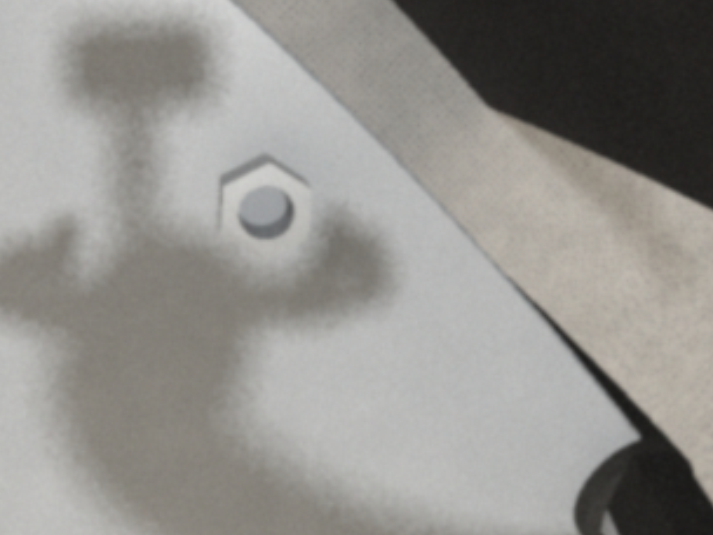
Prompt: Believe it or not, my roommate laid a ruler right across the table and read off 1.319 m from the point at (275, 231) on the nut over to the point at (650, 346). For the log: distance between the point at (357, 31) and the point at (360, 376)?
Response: 0.816 m

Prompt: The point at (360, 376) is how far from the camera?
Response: 0.364 m

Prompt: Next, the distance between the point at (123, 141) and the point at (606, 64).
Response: 0.457 m

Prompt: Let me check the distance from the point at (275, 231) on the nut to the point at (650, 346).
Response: 1.319 m

